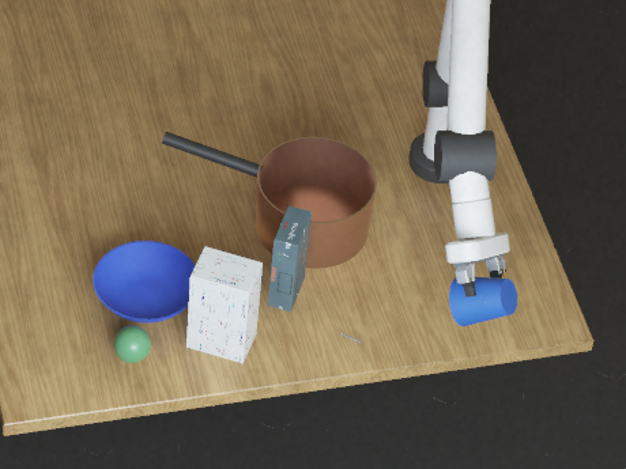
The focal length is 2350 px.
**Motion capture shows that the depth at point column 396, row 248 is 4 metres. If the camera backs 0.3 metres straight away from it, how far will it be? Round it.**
4.3 metres

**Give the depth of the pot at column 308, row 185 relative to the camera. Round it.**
approximately 4.1 metres

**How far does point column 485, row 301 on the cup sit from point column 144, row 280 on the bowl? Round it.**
approximately 0.6 metres

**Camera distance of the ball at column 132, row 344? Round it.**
approximately 3.7 metres

